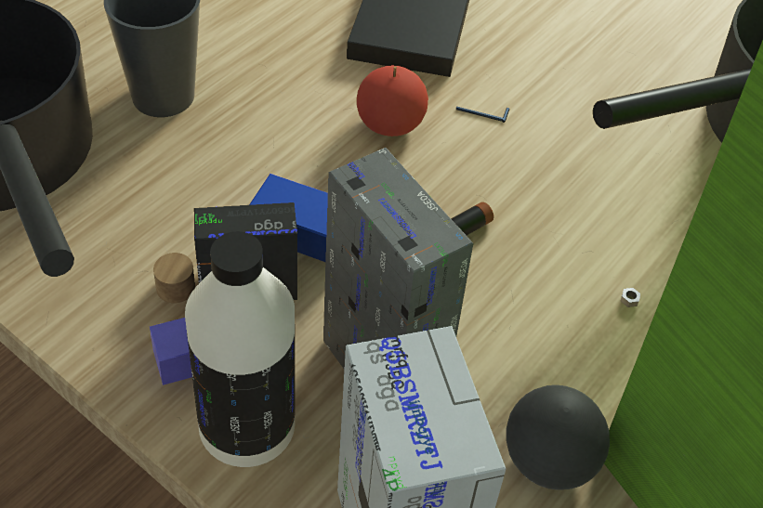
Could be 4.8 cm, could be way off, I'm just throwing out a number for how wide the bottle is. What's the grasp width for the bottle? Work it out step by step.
Distance ~ 66.1 cm
Edges: (189, 349), (294, 349)
Apparent size = 294 - 189 = 105 px
Focal length ~ 1090 px
Real size = distance * apparent size / focal length = 66.1 * 105 / 1090 = 6.4 cm
